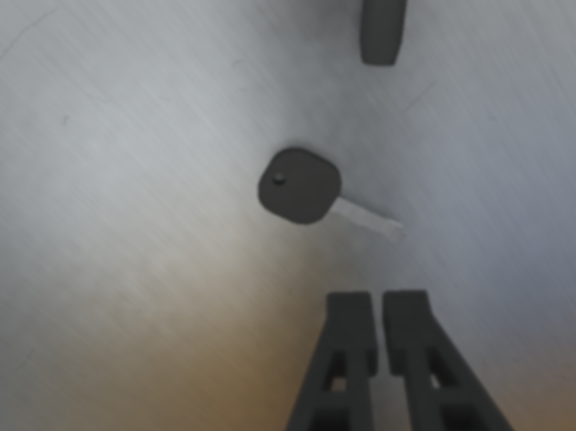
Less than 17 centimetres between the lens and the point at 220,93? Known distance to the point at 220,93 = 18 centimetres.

no

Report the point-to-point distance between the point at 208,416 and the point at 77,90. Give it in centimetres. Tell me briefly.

It comes to 13.5 centimetres.

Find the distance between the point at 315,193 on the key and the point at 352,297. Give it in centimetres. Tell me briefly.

Straight line: 8.2 centimetres.

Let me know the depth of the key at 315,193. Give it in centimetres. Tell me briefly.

It's 19.3 centimetres away.

